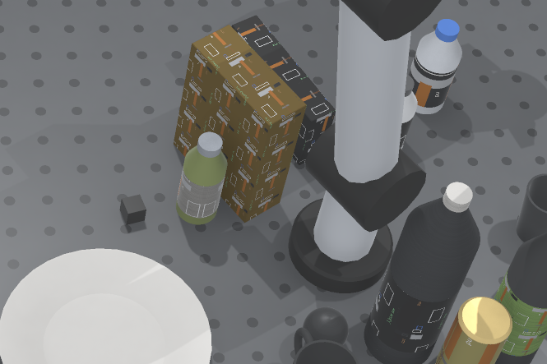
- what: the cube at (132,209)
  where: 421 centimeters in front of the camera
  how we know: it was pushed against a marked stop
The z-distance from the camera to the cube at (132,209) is 421 centimeters.
